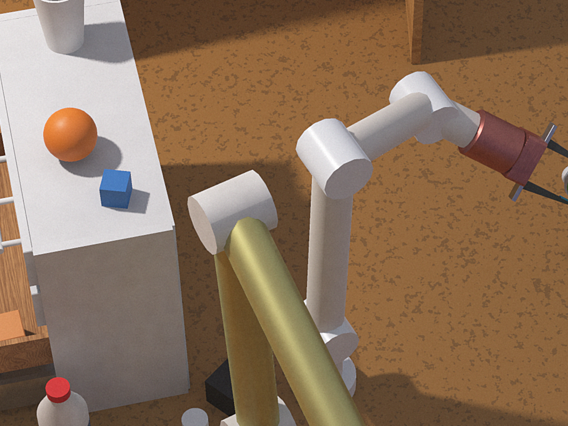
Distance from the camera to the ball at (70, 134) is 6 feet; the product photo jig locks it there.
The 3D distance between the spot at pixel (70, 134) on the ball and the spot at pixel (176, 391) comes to 1 foot.
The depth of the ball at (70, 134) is 6 feet.
